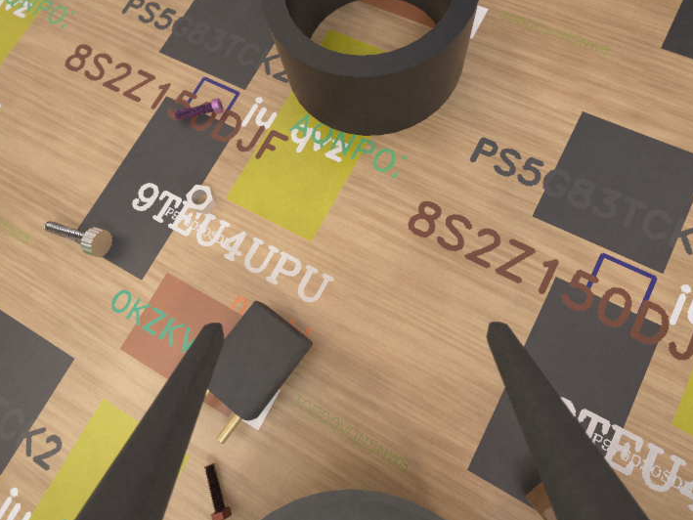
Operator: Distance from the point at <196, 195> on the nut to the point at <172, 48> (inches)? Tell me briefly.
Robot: 3.8 in
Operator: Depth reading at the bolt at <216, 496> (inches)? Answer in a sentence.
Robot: It's about 7.4 in away.
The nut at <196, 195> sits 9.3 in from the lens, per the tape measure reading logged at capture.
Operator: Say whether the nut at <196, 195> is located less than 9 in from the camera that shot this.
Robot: No.
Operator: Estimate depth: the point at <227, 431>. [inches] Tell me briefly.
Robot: Depth: 7.7 in.
